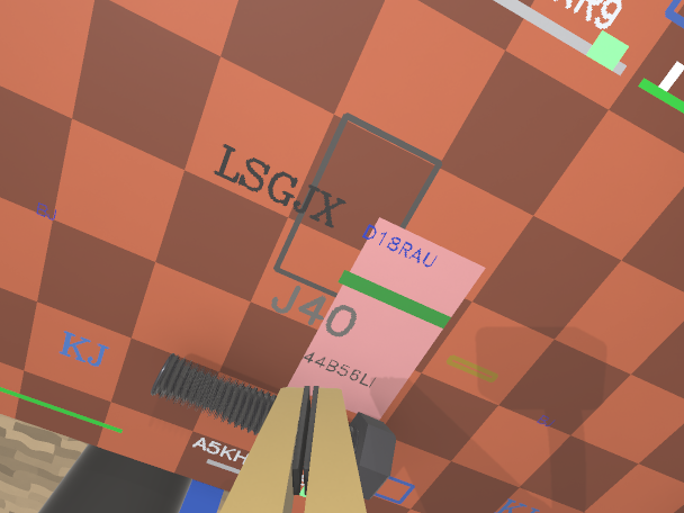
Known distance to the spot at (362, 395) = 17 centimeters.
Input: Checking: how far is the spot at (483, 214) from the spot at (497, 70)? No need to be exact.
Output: 4 centimeters
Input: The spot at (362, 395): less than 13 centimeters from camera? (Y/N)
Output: N
